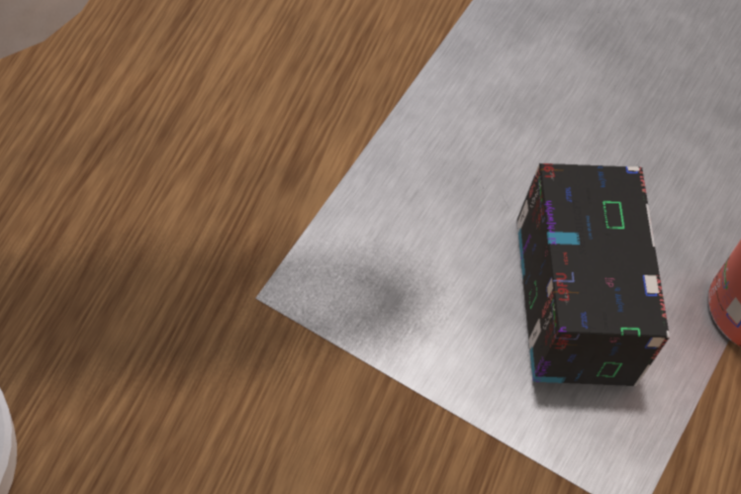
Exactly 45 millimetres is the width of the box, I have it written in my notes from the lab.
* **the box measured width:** 45 millimetres.
